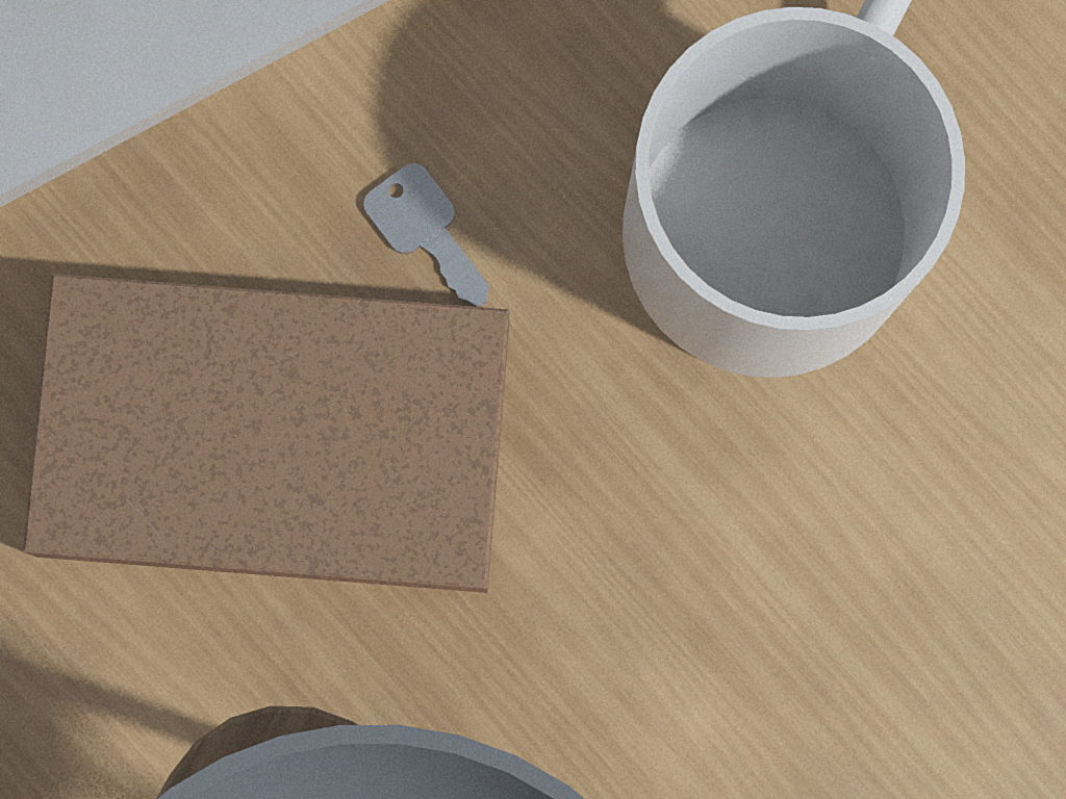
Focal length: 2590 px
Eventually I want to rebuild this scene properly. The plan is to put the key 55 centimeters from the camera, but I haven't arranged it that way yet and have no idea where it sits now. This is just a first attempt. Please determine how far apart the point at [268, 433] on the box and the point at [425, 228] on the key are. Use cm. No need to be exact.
7
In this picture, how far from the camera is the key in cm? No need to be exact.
68
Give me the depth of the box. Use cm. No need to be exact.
65
